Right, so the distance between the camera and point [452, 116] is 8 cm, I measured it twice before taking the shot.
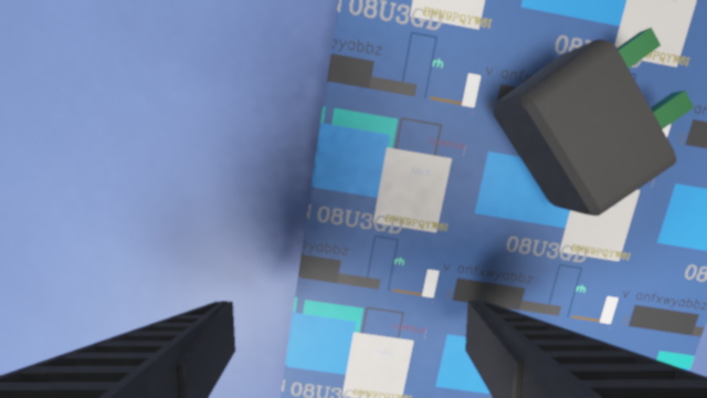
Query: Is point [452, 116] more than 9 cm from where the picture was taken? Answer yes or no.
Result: no
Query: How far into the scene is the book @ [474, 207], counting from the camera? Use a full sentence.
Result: The book @ [474, 207] has a depth from the camera of 8 cm.
